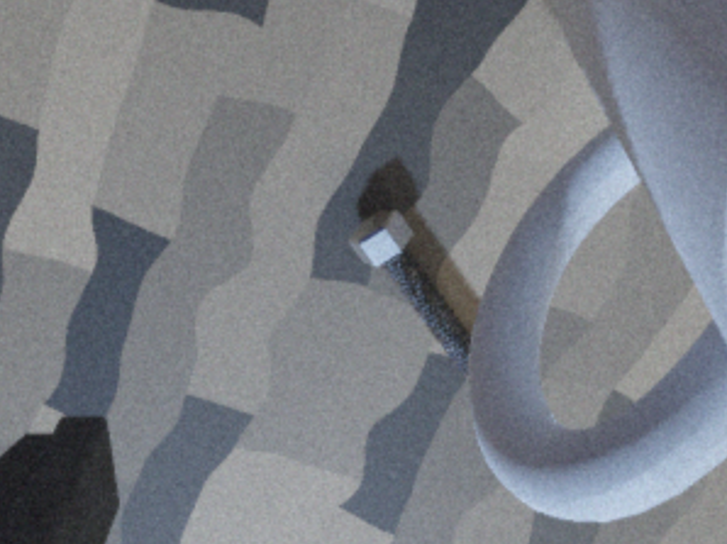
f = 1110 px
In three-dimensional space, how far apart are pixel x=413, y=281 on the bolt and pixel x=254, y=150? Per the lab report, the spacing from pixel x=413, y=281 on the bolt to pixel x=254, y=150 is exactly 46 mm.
46 mm

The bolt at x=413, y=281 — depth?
249 mm

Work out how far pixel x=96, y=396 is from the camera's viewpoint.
275 mm

